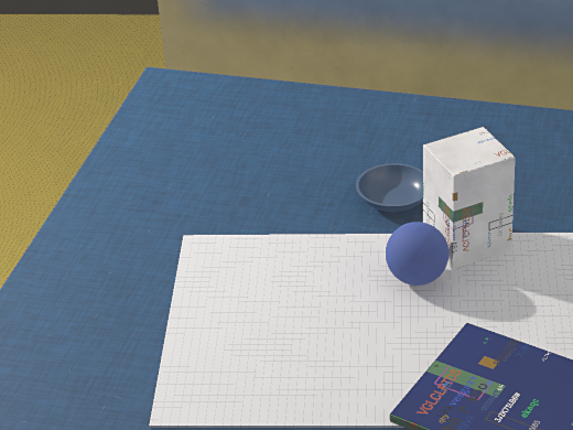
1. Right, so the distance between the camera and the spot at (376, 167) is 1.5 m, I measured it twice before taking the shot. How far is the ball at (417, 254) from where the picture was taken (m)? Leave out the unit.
1.34
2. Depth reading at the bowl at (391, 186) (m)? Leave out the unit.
1.5
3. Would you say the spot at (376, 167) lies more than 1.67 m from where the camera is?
nope
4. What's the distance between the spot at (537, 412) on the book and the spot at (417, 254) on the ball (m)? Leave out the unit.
0.18
